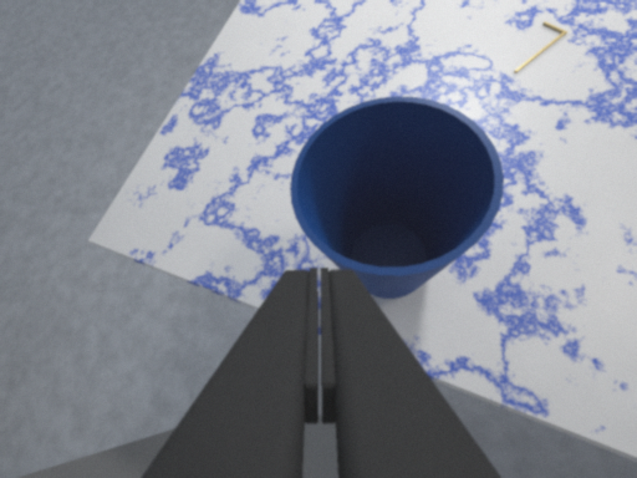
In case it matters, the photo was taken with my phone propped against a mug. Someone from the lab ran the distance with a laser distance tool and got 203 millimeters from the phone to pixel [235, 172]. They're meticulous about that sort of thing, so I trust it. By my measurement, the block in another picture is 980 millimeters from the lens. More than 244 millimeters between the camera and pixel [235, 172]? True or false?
False.
